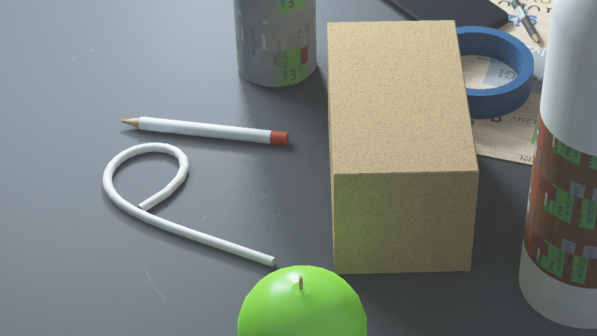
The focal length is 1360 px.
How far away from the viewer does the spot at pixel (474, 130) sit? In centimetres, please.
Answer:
107.7
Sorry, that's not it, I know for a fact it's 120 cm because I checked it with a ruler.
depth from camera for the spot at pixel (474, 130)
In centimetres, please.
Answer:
120
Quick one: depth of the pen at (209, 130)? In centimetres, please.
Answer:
119.5
